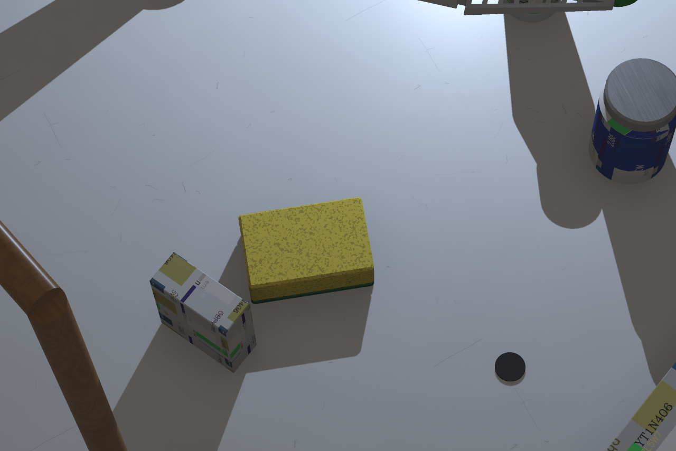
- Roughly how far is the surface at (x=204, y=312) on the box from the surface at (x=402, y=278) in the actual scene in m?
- About 0.19m.
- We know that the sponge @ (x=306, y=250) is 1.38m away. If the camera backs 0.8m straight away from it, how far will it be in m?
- 2.18m.
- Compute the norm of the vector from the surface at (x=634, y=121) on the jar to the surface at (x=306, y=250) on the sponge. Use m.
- About 0.26m.
